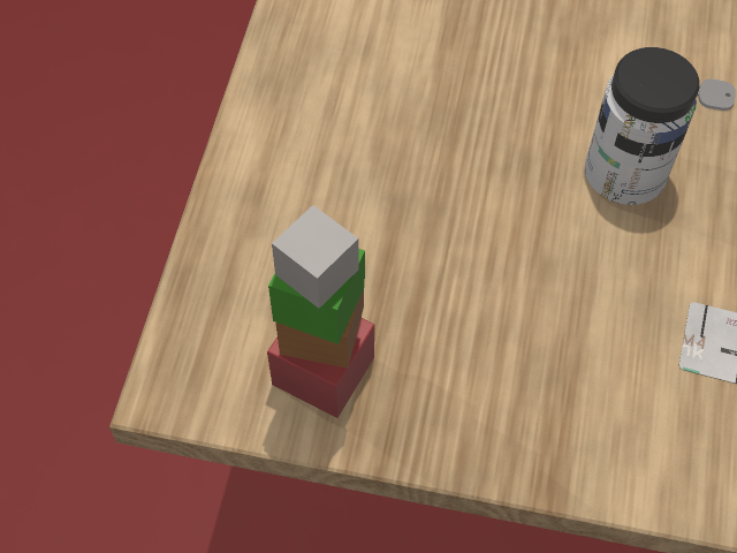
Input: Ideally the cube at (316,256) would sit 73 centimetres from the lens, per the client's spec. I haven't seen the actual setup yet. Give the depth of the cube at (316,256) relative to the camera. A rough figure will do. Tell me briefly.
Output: I'd say 62 centimetres.
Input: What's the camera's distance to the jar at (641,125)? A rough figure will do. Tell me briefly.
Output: It's 76 centimetres away.
